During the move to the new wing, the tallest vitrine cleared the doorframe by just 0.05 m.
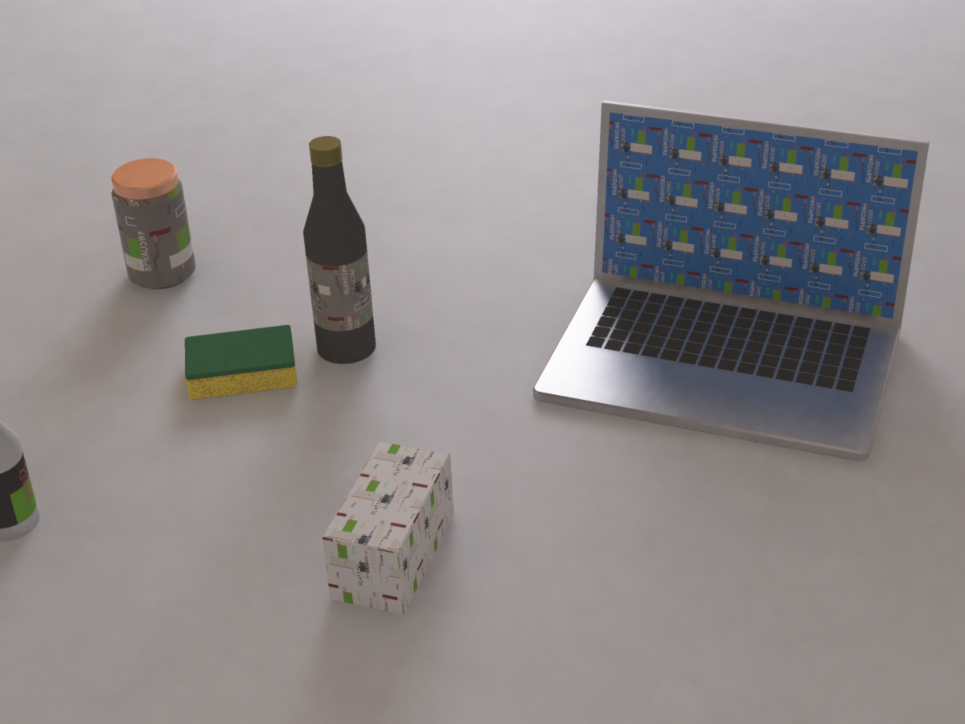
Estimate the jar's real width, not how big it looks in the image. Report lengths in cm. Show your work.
Depth ≈ 163.6 cm
Endpoints: (118, 229), (188, 217)
Size in the image = √((188 − 118)² + (229 − 217)²) = 71 px
Focal length ≈ 1540 px
Physical size = depth × size in the image / focal length = 163.6 × 71 / 1540 = 7.5 cm
